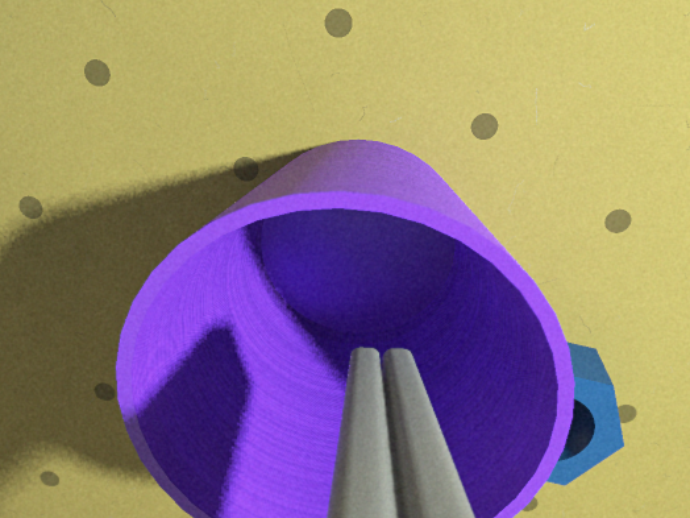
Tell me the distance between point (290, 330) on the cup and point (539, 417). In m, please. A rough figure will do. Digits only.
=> 0.09
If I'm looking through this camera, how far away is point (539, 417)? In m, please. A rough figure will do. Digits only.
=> 0.15
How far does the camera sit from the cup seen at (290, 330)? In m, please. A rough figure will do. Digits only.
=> 0.22
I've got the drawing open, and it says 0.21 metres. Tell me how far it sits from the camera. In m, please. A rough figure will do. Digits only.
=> 0.21
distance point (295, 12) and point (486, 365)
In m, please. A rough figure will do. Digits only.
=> 0.1
